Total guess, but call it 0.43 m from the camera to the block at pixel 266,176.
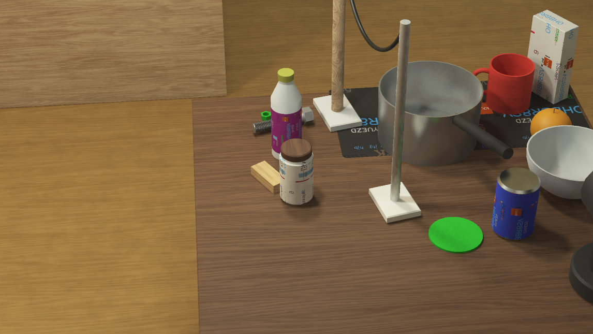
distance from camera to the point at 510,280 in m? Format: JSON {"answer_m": 1.89}
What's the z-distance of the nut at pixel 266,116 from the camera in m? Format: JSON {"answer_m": 2.27}
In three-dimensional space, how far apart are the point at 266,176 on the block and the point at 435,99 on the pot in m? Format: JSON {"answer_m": 0.41}
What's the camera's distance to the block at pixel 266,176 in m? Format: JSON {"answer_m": 2.1}
